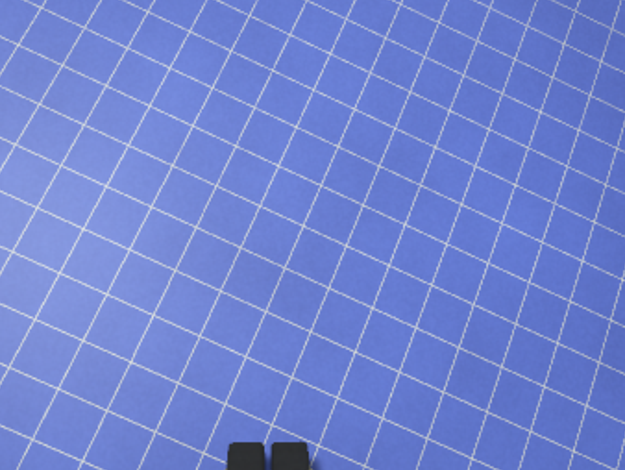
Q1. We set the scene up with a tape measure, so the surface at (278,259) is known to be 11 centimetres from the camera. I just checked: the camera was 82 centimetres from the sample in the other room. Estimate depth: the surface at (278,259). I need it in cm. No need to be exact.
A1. 11 centimetres

